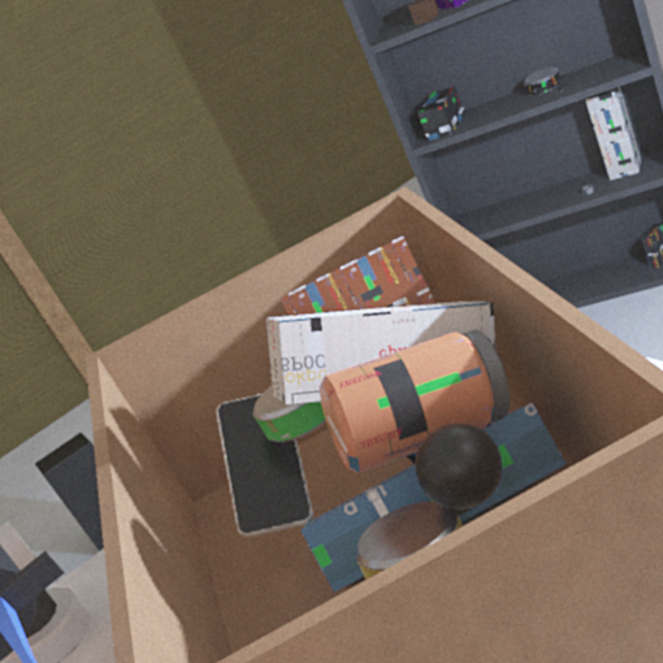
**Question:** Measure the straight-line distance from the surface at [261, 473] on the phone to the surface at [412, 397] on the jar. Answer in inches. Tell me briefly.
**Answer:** About 10.4 inches apart.

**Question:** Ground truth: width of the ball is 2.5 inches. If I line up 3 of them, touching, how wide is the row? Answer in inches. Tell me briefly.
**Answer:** That comes to 7.5 inches.

